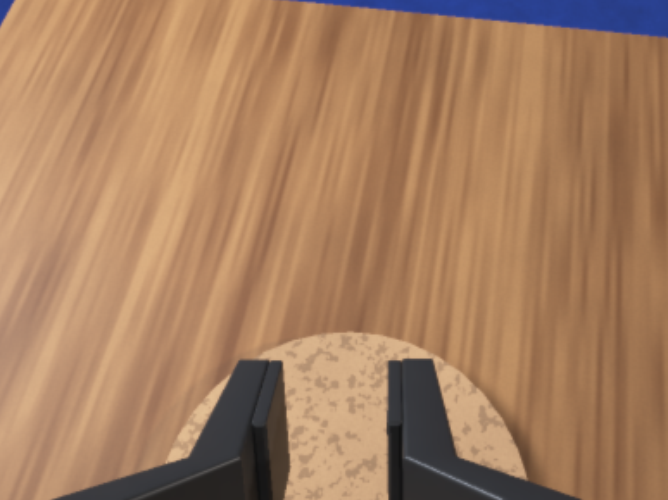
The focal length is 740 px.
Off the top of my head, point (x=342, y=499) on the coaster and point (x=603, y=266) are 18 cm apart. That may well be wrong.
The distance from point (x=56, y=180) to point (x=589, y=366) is 16.7 cm.
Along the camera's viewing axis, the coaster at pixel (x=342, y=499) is 17.9 cm out.
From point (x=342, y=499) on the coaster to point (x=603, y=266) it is 9.6 cm.
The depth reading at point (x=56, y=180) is 23.6 cm.
